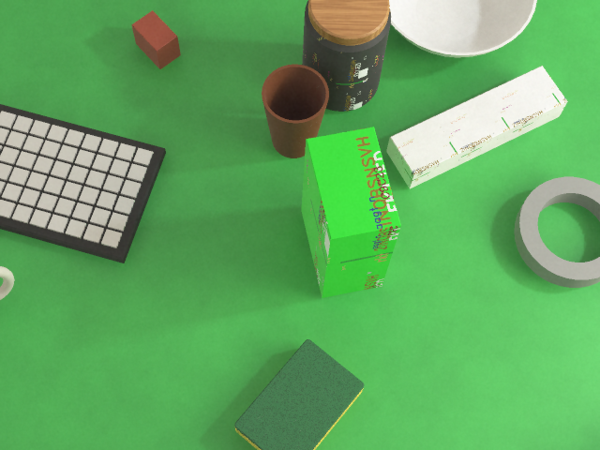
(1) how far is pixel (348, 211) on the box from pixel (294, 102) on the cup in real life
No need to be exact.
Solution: 22 centimeters
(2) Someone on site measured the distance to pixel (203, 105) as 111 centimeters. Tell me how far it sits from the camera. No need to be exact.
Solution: 111 centimeters
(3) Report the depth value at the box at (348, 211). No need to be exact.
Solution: 88 centimeters
